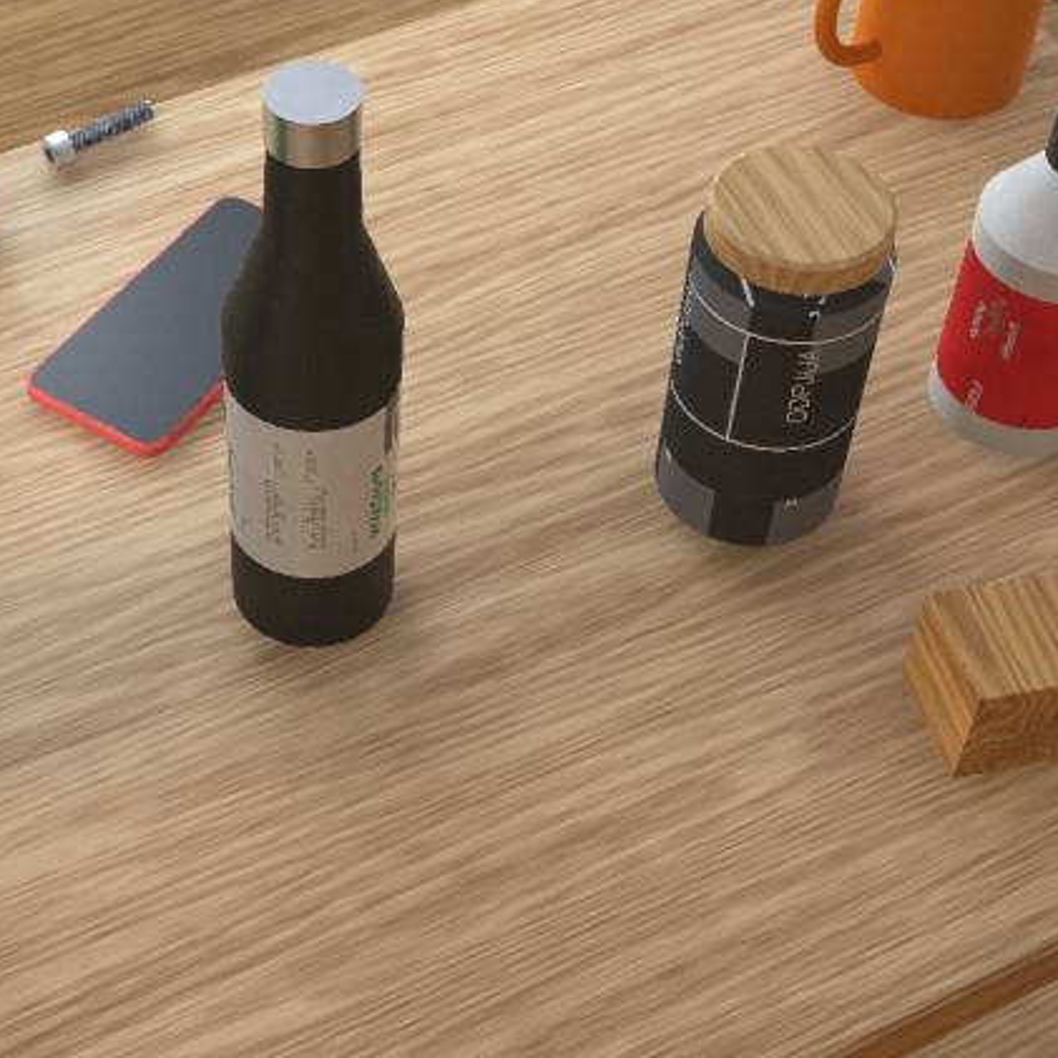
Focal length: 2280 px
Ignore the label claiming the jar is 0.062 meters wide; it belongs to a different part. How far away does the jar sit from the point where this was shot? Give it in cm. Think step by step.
True size ≈ 6.7 cm
Edges: (679, 321), (869, 369)
Apparent size = √((869 − 679)² + (369 − 321)²) = 196 px
Distance from the camera = focal length × true size ÷ apparent size = 2280 × 6.7 ÷ 196 = 77.9 cm
